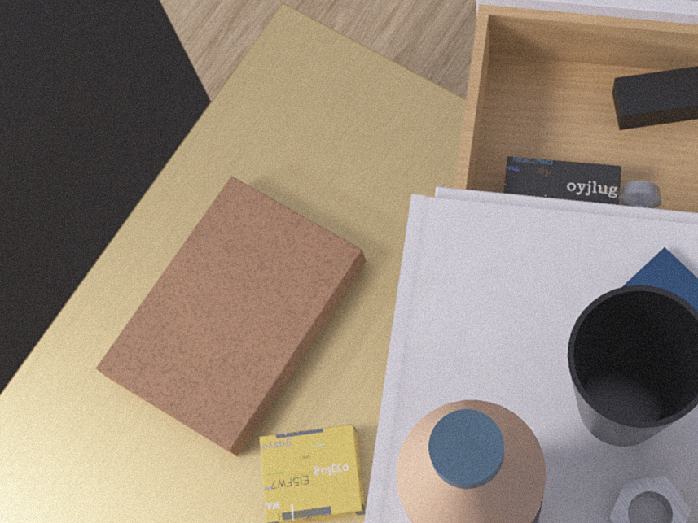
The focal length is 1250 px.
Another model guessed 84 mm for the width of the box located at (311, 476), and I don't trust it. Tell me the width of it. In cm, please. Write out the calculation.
Distance: about 112.3 cm
Edge pixels: (263, 482), (360, 469)
Size in pixels = sqrt((360 - 263)^2 + (482 - 469)^2) = 98 px
Actual size = distance * size in pixels / focal length = 112.3 * 98 / 1250 = 8.8 cm
